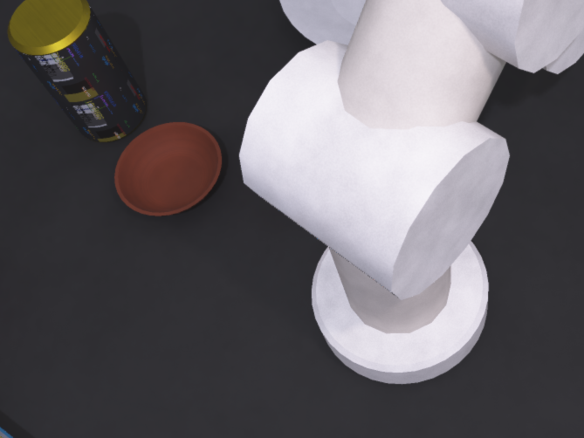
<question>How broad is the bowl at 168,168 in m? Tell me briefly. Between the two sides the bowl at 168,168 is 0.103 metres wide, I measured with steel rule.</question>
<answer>It's 0.103 metres.</answer>
